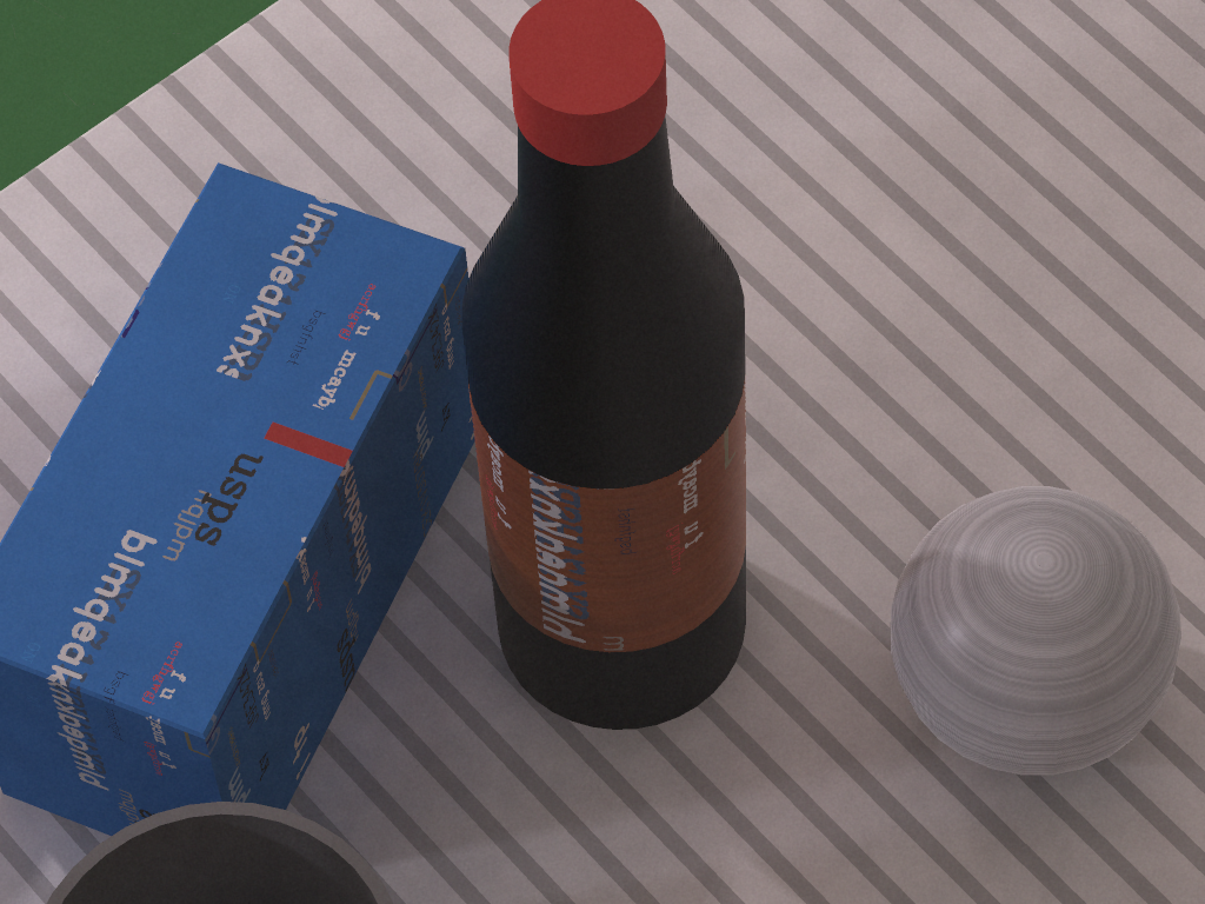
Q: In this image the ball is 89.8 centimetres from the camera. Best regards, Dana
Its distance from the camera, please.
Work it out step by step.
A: Depth = 89.8 cm, as given
No estimate is needed, so the answer is 89.8 cm.
